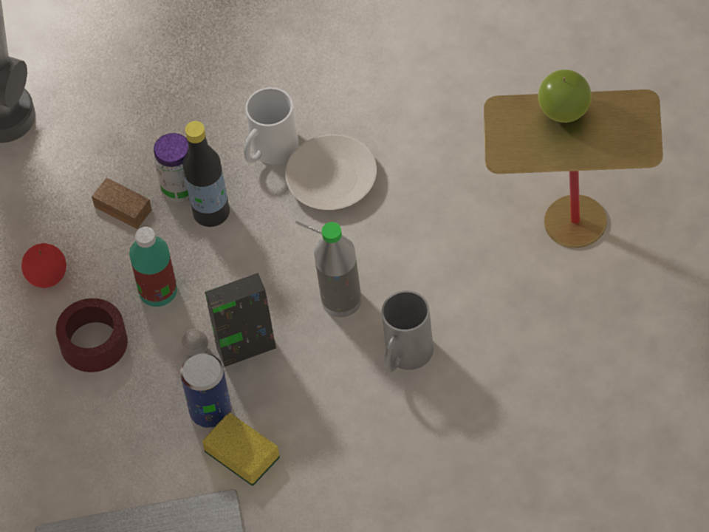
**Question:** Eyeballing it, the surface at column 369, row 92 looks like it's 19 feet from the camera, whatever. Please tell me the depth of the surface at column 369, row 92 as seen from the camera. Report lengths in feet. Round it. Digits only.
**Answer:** 17

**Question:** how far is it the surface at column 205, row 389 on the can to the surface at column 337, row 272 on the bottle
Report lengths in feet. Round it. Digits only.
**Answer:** 1

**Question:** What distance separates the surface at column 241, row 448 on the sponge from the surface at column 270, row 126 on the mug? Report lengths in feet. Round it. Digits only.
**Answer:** 2

